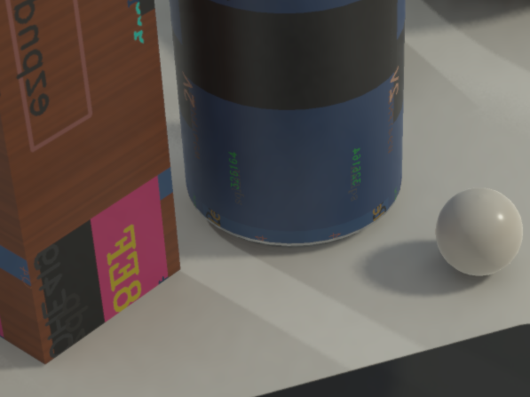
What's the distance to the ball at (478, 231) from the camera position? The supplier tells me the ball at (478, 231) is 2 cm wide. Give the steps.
Actual size ≈ 2.0 cm (given)
Edge pixels: (436, 231), (522, 231)
Size in pixels = 522 − 436 = 86 px
Focal length ≈ 1710 px
Distance = focal length × actual size / size in pixels = 1710 × 2.0 / 86 = 39.8 cm
